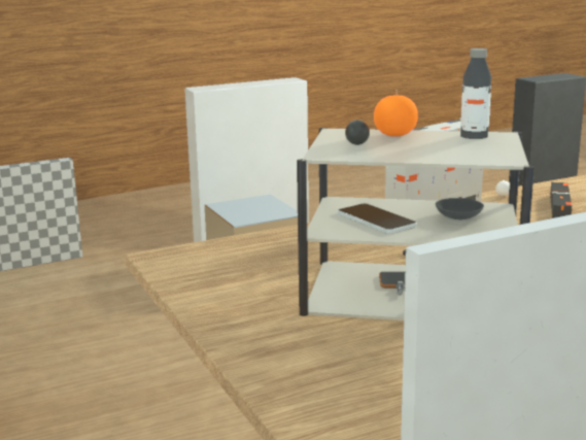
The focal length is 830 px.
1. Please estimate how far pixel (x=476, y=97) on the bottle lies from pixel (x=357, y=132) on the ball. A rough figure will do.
0.2 m
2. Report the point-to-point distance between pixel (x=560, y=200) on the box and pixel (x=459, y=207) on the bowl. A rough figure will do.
0.5 m
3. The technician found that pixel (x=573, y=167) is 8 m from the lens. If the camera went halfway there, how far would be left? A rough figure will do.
4 m
